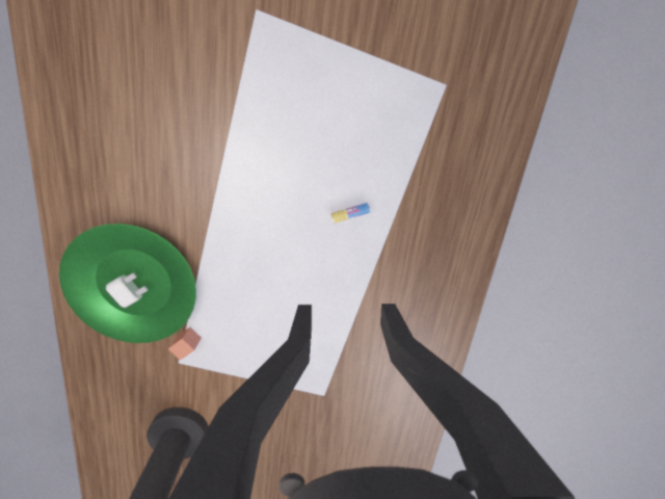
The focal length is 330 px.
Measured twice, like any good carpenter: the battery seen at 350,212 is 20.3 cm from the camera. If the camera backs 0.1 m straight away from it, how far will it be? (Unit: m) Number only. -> 0.303
